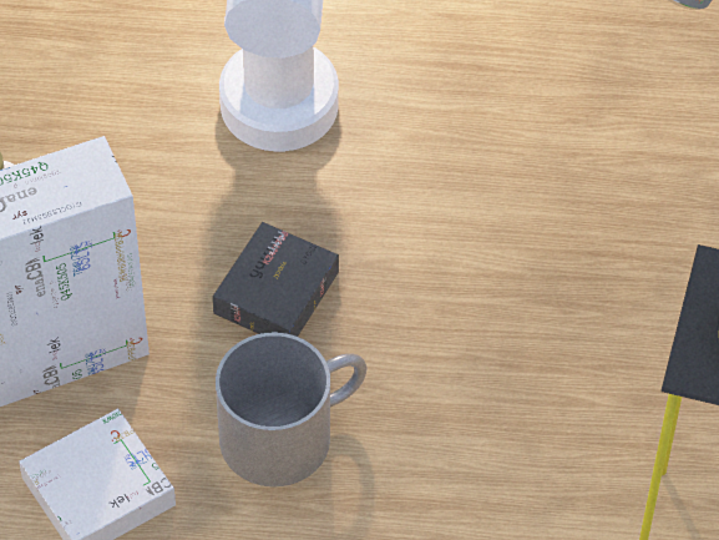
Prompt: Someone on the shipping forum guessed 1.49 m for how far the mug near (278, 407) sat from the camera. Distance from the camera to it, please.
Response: 2.07 m, roughly.

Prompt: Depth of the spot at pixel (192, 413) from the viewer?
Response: It's about 2.08 m away.

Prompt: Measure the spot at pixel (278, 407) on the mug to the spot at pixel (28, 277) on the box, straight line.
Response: It comes to 0.24 m.

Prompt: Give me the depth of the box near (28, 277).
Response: Depth: 1.95 m.

